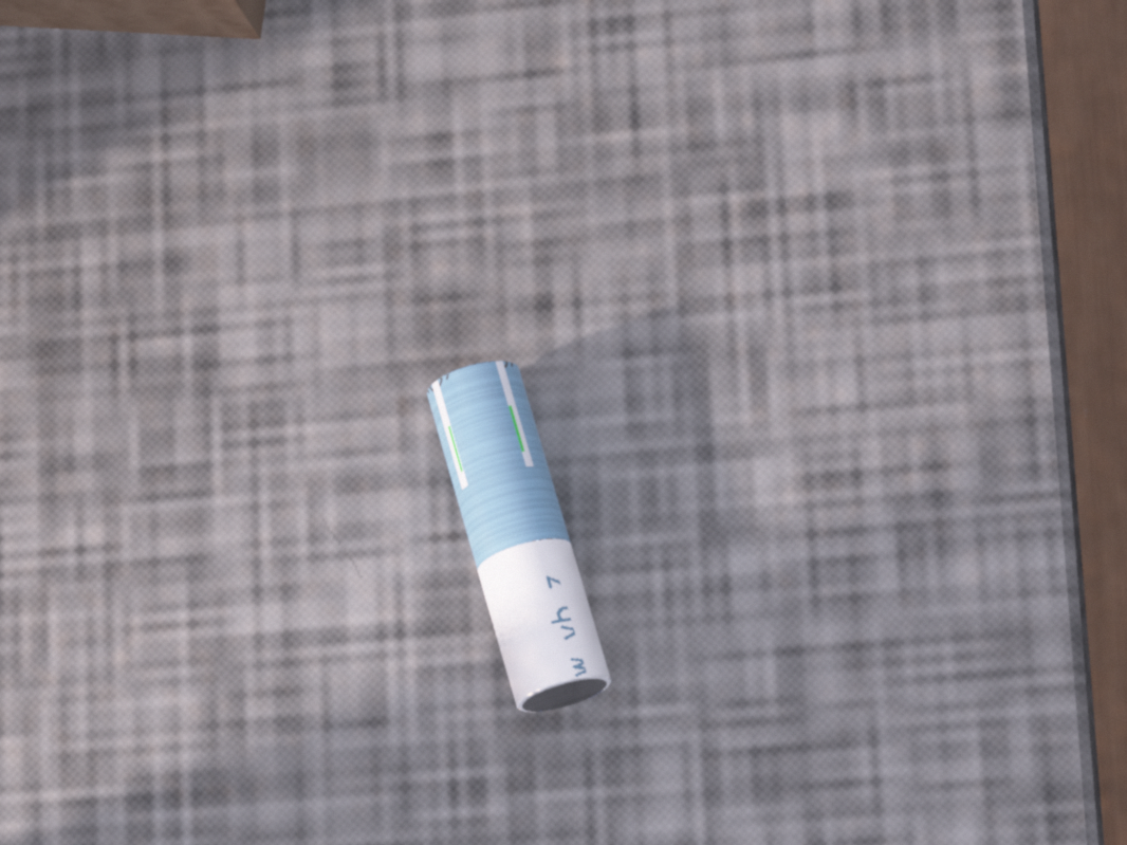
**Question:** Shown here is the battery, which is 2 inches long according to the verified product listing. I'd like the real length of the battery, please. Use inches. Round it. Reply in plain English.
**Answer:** 2 inches, as you mentioned.

